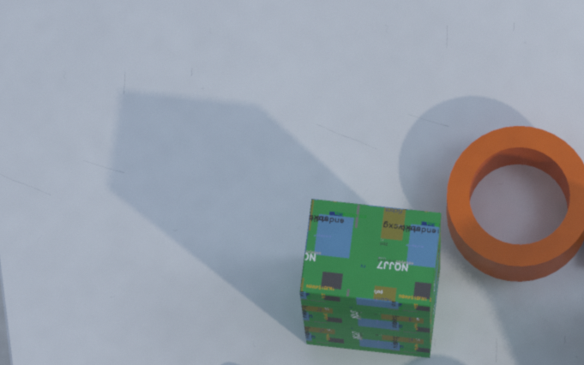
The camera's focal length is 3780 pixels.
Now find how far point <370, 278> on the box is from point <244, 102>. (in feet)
0.9 feet.
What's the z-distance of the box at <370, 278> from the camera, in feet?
8.9 feet.
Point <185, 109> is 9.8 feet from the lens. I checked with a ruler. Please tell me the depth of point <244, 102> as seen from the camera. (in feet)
9.8 feet.
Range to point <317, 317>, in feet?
9.3 feet.
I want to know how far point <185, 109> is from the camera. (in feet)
9.8 feet.
